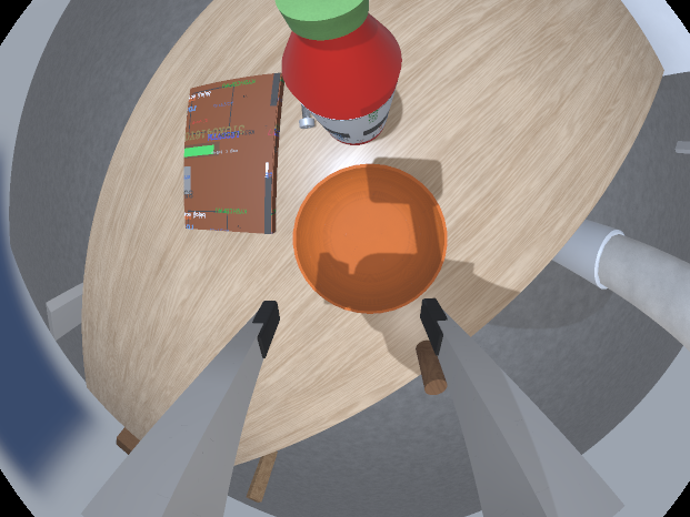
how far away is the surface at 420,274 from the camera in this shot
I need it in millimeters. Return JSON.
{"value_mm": 248}

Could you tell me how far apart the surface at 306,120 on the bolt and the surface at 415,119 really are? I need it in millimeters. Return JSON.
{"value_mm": 107}

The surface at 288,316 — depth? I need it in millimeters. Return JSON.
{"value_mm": 301}

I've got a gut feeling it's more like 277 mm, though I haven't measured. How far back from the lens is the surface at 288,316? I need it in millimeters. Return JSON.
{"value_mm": 301}

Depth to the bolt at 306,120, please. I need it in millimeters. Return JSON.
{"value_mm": 216}

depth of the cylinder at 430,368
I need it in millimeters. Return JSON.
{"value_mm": 245}

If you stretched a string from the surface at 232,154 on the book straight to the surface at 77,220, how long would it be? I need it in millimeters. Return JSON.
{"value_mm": 2202}

